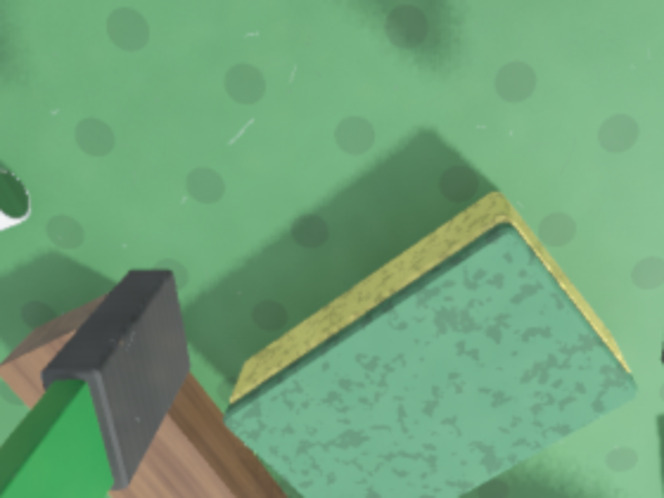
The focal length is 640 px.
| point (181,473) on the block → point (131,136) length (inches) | 3.8 |
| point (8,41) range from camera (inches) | 6.5 |
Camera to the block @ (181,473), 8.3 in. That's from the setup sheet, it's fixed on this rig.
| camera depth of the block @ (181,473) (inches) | 8.3 |
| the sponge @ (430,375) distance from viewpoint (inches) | 6.9 |
